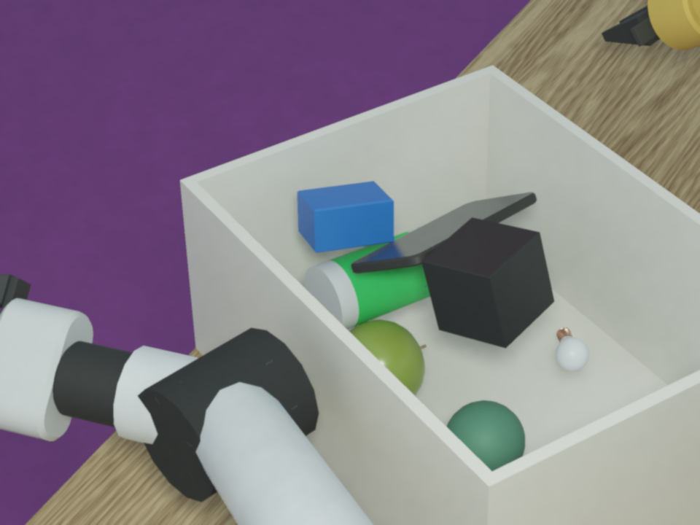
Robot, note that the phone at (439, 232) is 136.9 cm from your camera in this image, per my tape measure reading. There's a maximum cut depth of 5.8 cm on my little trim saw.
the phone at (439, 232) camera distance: 136.9 cm
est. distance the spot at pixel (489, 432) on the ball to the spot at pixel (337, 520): 32.9 cm
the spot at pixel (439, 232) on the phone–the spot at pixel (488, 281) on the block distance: 11 cm
